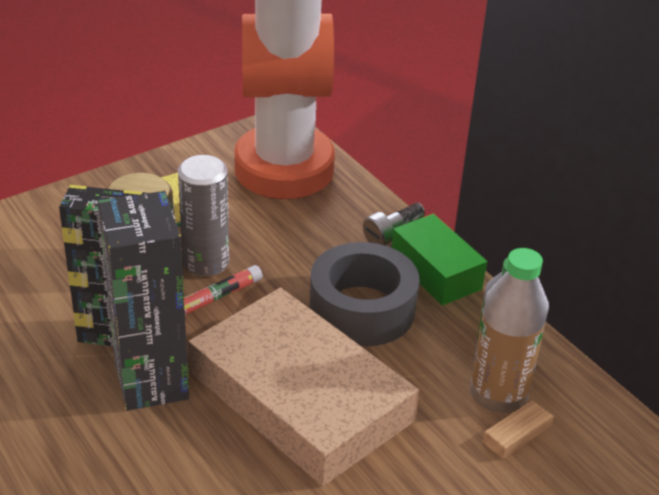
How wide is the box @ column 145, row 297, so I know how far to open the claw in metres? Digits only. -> 0.071
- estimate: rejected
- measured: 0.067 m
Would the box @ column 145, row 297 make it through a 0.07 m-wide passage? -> Yes.
